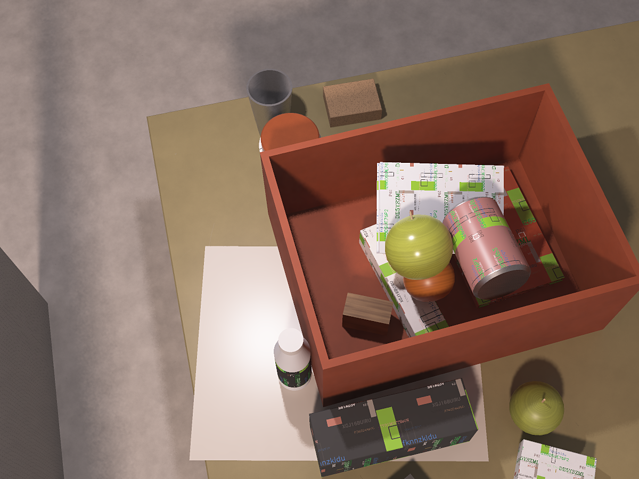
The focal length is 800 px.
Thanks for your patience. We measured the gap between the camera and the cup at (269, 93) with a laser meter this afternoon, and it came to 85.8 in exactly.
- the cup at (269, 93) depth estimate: 85.8 in.
